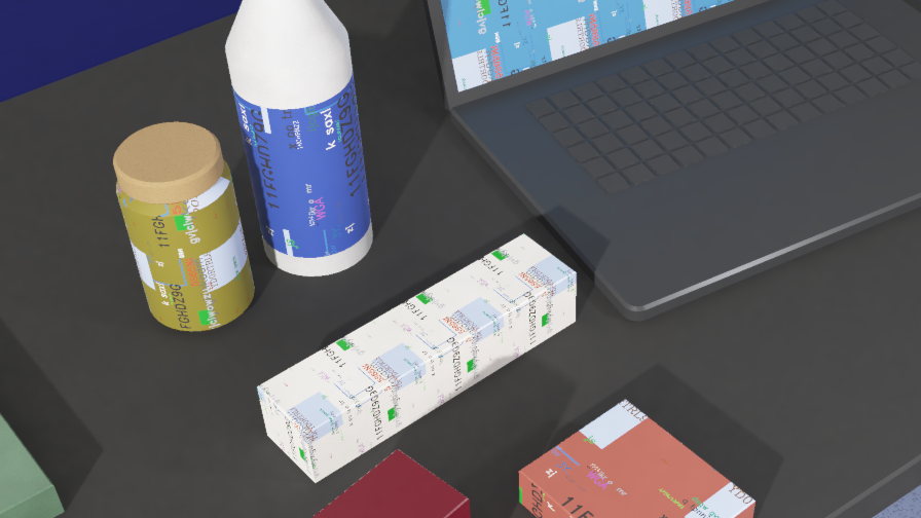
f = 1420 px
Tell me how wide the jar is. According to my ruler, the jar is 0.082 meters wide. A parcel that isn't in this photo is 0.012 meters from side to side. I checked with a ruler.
0.082 meters
